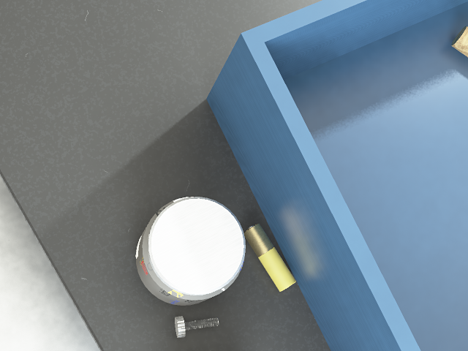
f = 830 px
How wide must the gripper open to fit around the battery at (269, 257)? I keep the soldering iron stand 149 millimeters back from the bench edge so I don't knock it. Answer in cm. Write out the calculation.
Distance ≈ 77.9 cm
Opposite edges: (261, 262), (277, 252)
Size in pixels = √((277 − 261)² + (262 − 252)²) = 19 px
True size = distance × size in pixels ÷ focal length = 77.9 × 19 ÷ 830 = 1.8 cm
